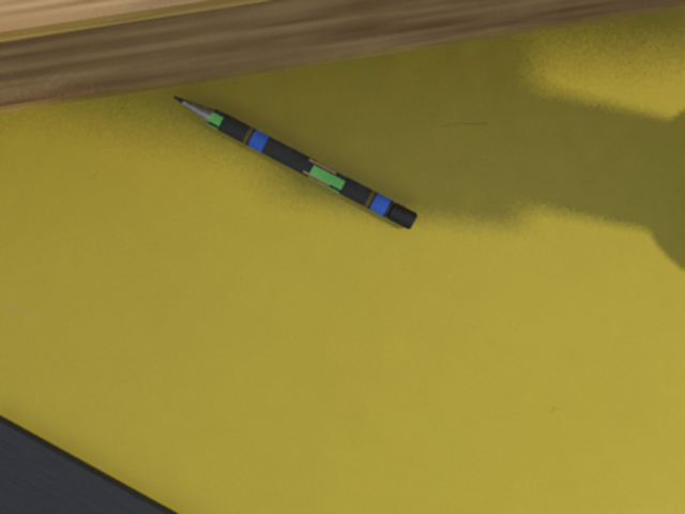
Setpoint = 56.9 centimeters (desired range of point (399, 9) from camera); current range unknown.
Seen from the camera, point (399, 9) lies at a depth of 86.1 centimeters.
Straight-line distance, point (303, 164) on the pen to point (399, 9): 8.5 centimeters.
